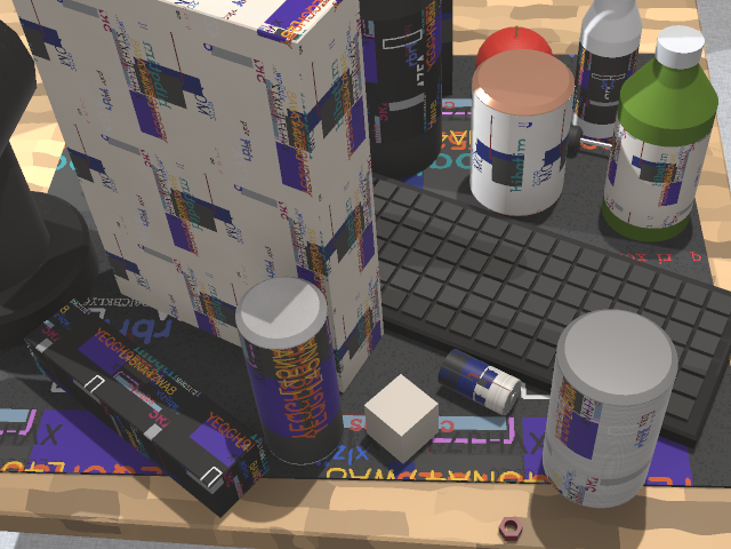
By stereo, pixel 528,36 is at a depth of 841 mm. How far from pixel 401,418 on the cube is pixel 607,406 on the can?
144 mm.
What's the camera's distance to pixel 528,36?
841 mm.
